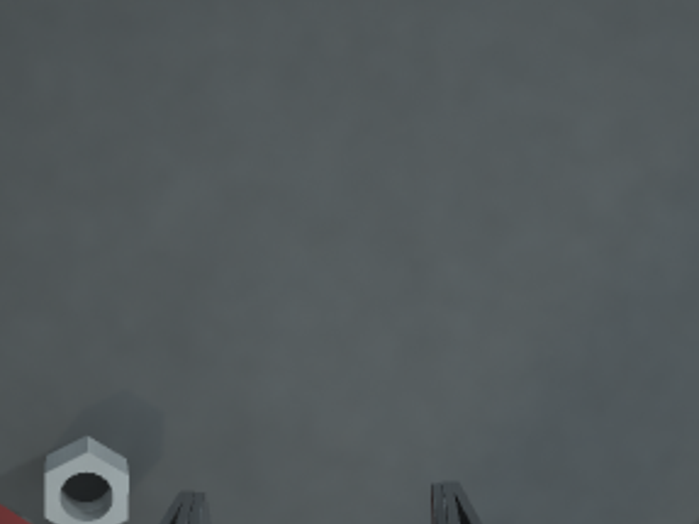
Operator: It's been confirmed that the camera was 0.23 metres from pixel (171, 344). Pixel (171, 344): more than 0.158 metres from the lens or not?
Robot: yes
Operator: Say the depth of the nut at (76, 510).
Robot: 0.223 metres
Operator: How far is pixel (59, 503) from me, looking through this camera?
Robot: 0.215 metres
